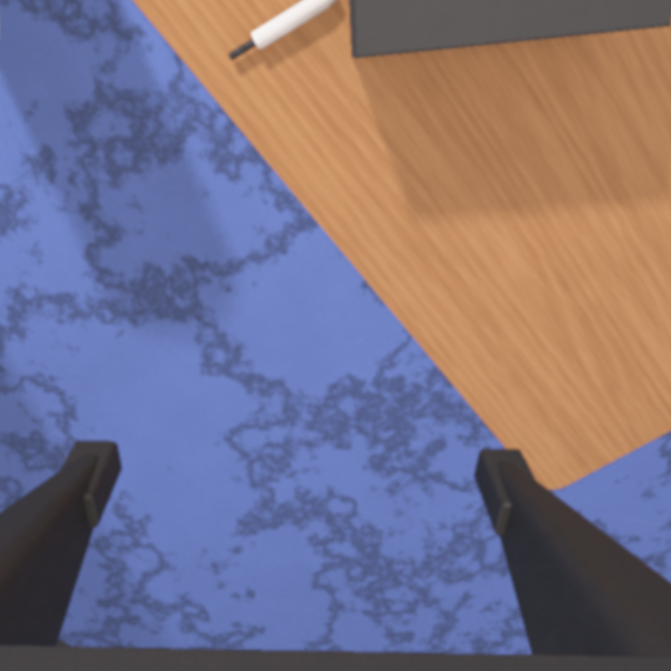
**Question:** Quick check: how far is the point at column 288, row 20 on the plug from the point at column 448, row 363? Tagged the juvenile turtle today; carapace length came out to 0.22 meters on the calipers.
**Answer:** ~0.201 meters

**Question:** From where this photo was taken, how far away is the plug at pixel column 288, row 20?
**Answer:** ~0.274 meters

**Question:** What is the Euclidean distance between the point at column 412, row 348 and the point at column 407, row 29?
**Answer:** ~0.173 meters

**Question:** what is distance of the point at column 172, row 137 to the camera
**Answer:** ~0.303 meters

